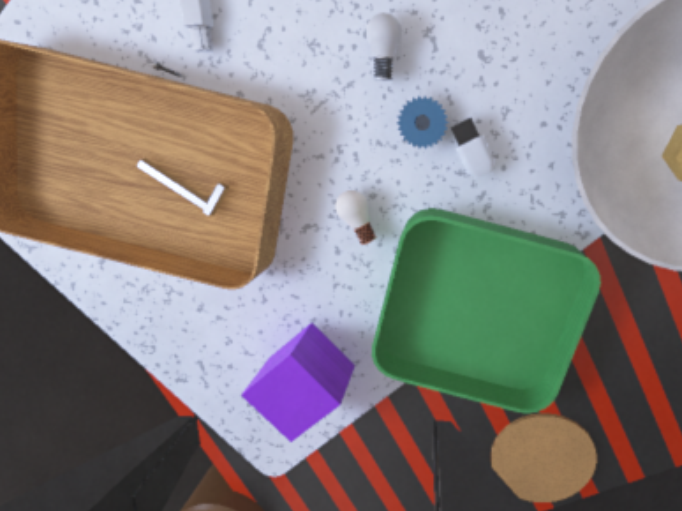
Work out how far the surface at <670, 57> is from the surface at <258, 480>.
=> 48.2 centimetres
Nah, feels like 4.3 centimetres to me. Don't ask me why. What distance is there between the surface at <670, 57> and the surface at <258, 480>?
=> 48.2 centimetres
